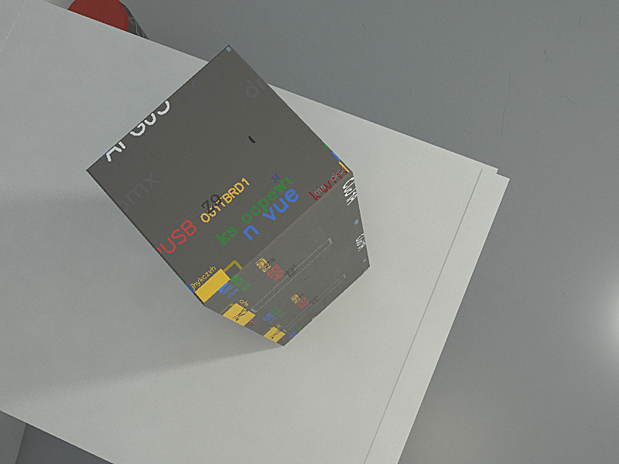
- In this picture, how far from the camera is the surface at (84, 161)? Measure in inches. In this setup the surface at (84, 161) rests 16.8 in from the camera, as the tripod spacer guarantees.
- That's given as 16.8 in.
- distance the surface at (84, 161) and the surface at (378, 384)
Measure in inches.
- It comes to 7.4 in.
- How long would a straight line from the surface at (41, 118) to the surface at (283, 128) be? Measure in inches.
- It comes to 9.4 in.
